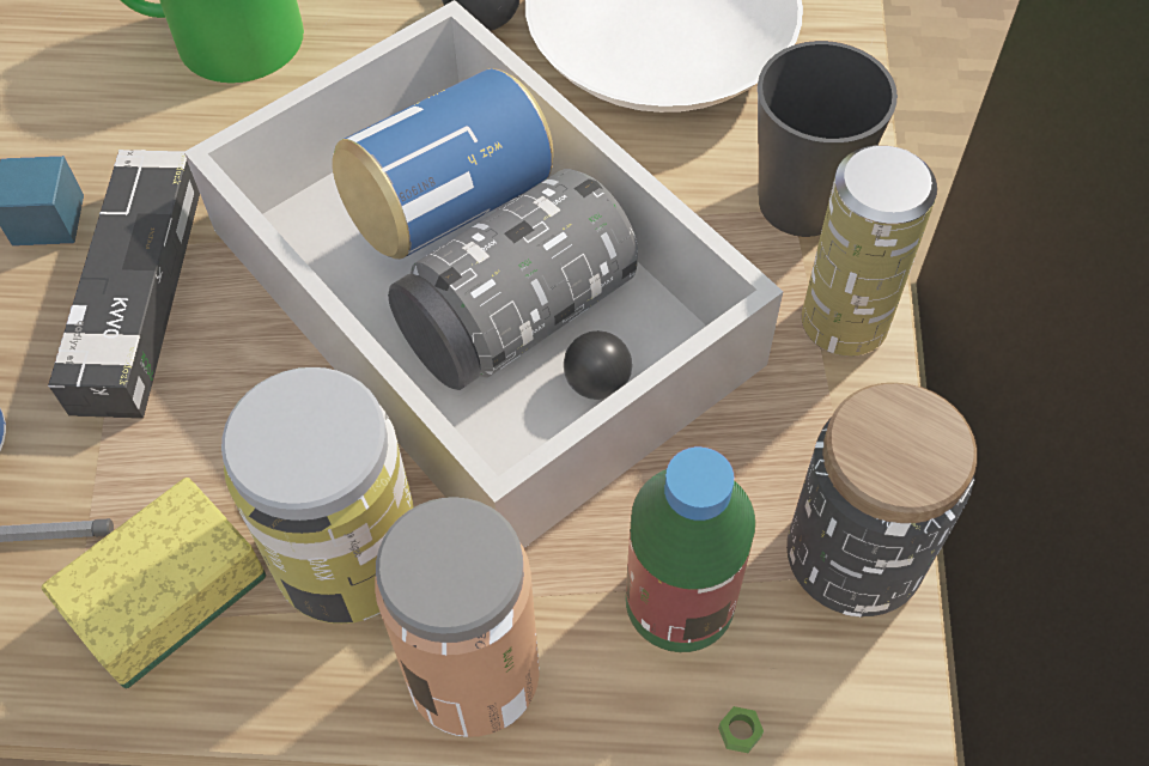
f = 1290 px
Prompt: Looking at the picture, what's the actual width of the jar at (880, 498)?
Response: About 72 mm.

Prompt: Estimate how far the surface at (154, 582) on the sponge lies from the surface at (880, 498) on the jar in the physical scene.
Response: Approximately 364 mm.

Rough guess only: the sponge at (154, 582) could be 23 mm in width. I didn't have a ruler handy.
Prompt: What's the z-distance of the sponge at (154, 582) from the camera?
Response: 660 mm, roughly.

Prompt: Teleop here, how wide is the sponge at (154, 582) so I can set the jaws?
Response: I'd estimate 91 mm.

